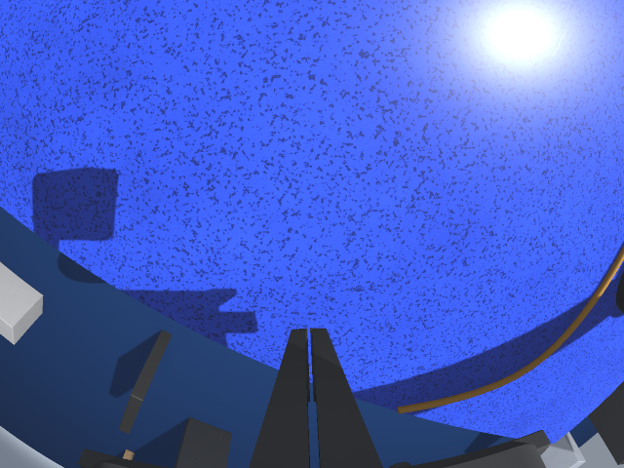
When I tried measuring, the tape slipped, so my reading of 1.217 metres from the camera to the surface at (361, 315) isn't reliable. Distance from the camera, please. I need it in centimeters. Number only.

19

